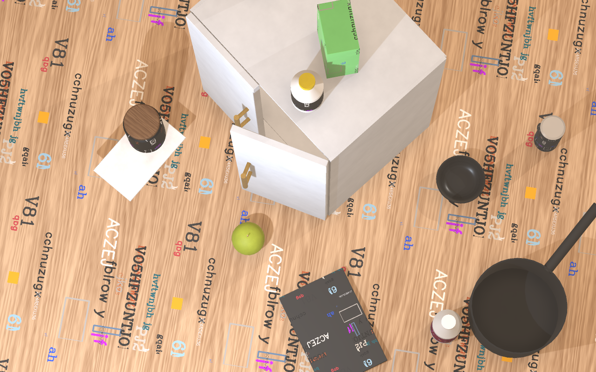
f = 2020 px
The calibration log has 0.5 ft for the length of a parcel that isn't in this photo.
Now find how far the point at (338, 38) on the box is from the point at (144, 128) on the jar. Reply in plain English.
The vector from the point at (144, 128) on the jar to the point at (338, 38) on the box has a length of 2.3 ft.
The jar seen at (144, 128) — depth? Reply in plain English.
The camera sees the jar seen at (144, 128) at a depth of 13.6 ft.
